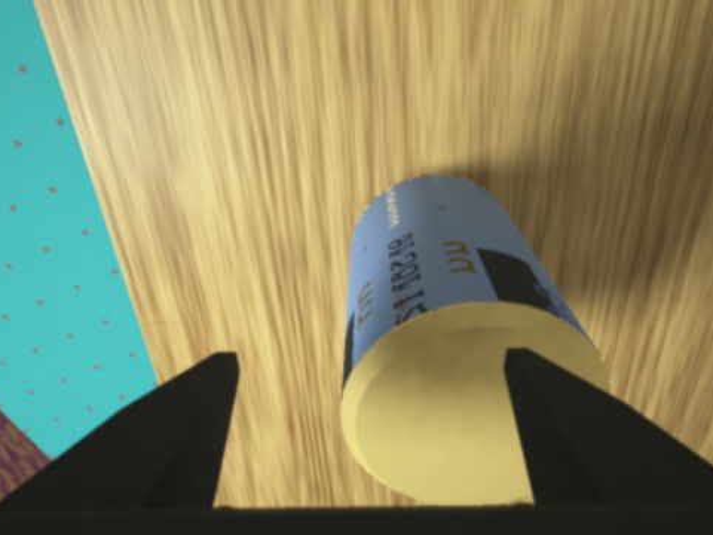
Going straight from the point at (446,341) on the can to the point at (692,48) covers 16.3cm.
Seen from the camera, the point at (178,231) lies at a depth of 23cm.
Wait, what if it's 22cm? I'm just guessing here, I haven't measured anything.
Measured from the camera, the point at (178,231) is 23cm away.
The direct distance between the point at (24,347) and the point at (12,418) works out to 5.5cm.
